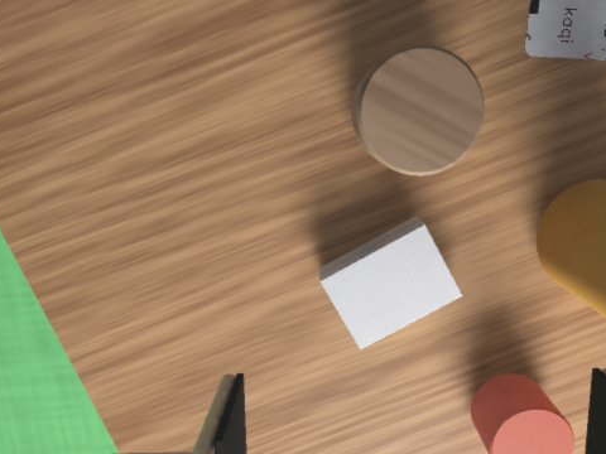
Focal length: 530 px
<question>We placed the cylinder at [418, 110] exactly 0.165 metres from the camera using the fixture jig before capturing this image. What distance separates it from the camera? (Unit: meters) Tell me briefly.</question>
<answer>I'll go with the given 0.165 metres.</answer>
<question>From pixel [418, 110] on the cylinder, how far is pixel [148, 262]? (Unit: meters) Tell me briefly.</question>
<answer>It comes to 0.12 metres.</answer>
